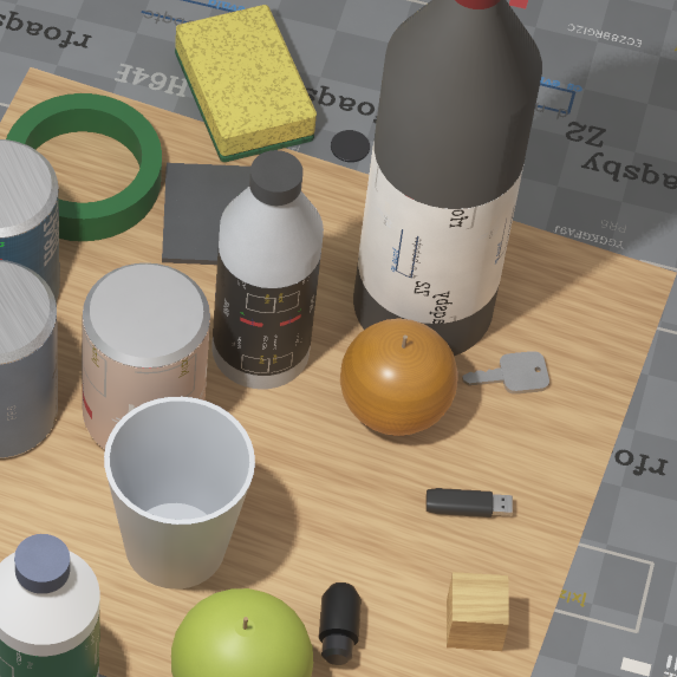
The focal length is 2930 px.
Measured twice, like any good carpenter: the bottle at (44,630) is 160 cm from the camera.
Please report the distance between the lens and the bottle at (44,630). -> 160 cm
